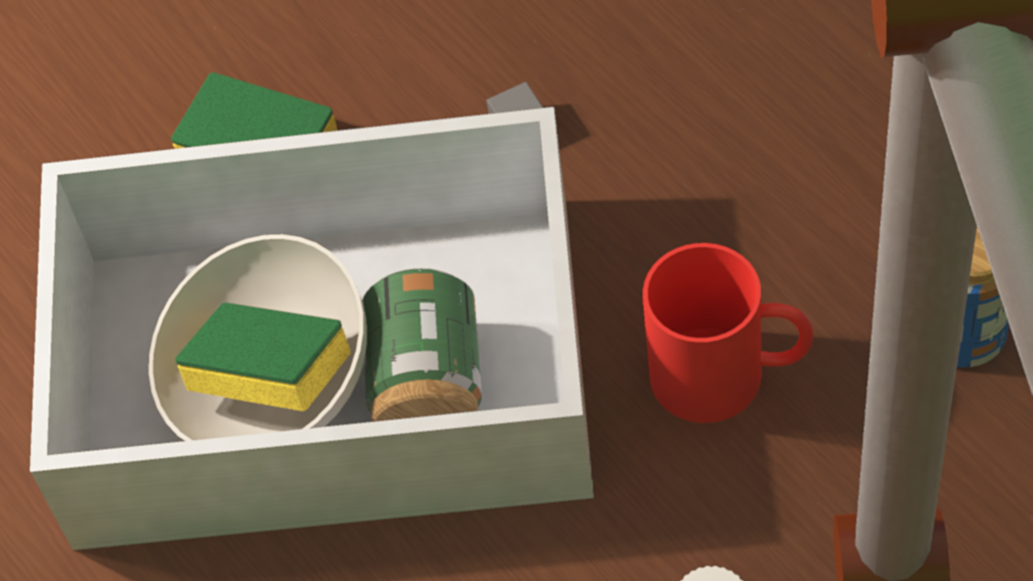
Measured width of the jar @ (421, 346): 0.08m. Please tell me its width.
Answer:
0.08m.
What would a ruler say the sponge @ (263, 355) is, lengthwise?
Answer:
0.11m.
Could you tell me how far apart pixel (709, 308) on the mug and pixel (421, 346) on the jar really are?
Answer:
0.22m.
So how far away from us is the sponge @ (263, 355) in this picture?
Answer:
1.75m.
